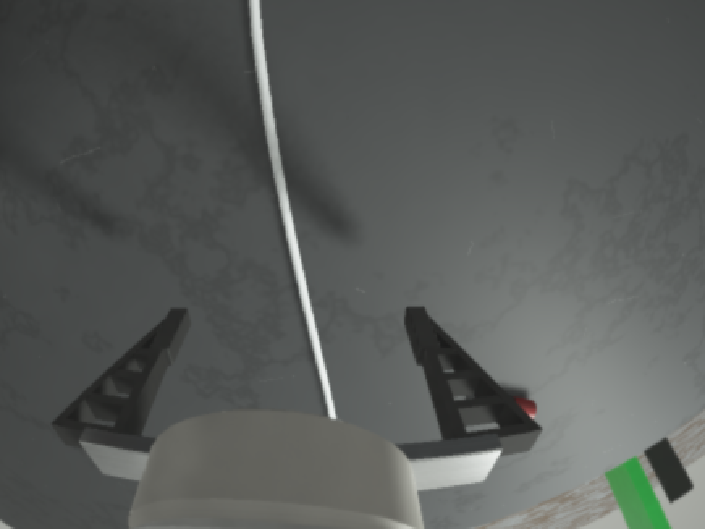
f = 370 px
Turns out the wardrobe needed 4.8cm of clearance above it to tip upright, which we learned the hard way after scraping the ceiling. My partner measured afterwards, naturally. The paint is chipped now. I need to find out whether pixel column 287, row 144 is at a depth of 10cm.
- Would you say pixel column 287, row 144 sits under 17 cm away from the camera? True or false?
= True
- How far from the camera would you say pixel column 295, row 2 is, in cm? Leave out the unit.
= 11
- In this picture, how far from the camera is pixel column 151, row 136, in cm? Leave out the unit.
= 13
